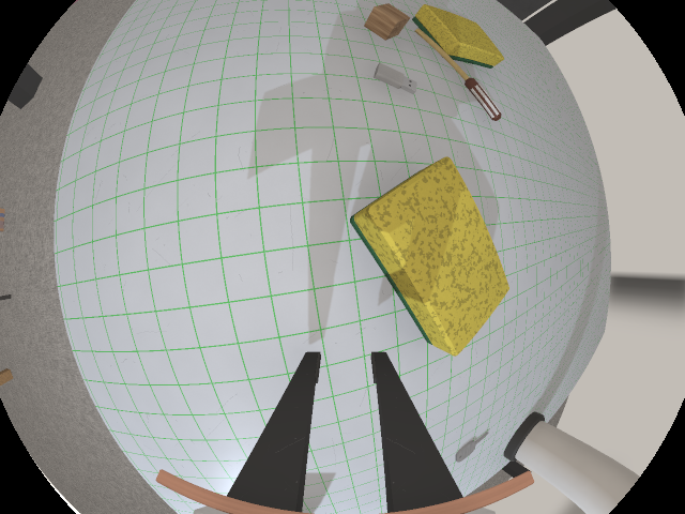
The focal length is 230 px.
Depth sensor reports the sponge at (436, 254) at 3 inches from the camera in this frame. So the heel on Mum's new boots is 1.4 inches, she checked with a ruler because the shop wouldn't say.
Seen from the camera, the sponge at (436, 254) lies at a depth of 3 inches.
